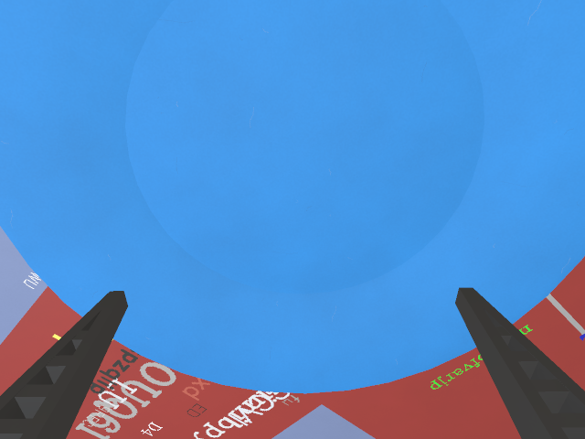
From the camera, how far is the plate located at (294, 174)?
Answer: The depth is 6.2 in.
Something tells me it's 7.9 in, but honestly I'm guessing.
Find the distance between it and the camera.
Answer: The camera is 6.2 in from the plate located at (294, 174).
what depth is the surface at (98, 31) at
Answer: Estimated at 5.1 in.
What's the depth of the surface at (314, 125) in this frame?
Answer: It's 5.8 in away.
